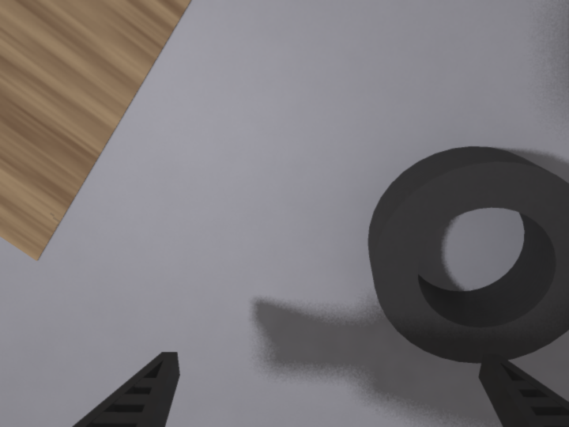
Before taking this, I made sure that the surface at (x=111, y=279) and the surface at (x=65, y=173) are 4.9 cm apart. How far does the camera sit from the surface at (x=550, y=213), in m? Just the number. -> 0.143
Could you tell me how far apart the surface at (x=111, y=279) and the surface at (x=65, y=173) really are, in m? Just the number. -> 0.049
